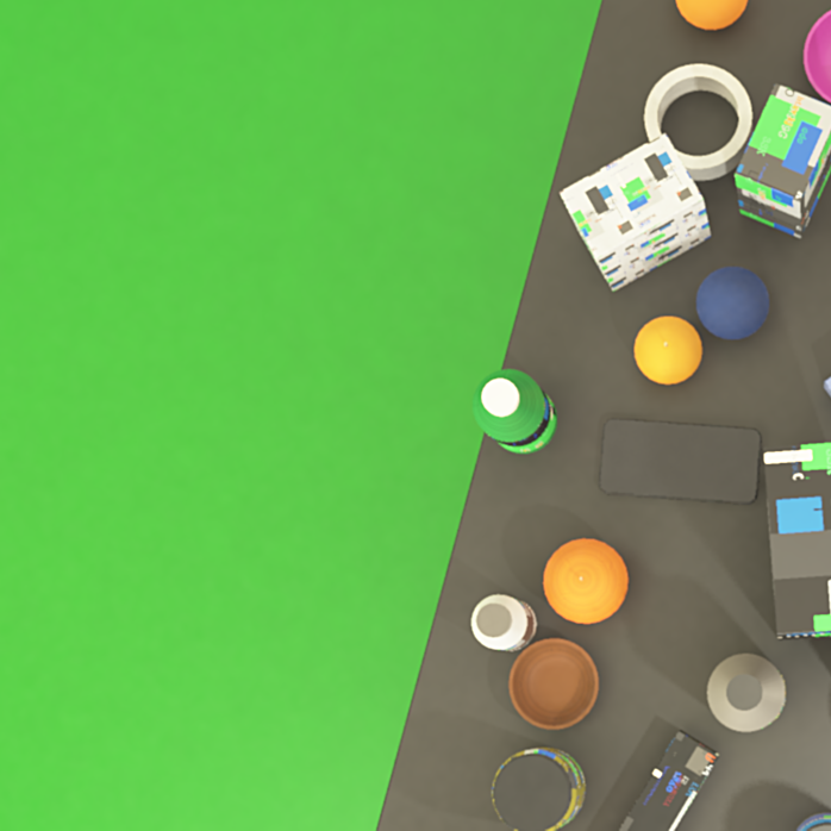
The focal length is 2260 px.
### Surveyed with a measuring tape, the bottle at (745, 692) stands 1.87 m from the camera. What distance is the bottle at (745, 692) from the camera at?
1.87 m.

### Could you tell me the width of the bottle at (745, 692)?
0.07 m.

